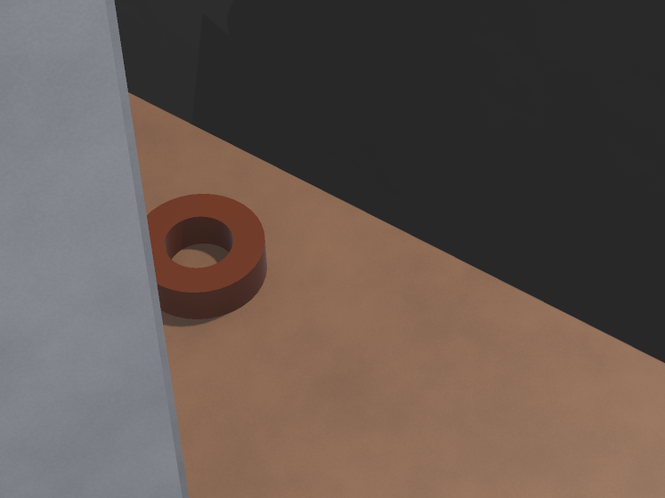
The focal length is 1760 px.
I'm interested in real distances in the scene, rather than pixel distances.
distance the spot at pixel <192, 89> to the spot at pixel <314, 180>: 132 mm.
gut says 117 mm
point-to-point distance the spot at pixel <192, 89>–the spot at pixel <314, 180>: 132 mm.
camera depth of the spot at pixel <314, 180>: 1473 mm.
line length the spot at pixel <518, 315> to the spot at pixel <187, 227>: 160 mm.
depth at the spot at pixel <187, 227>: 830 mm.
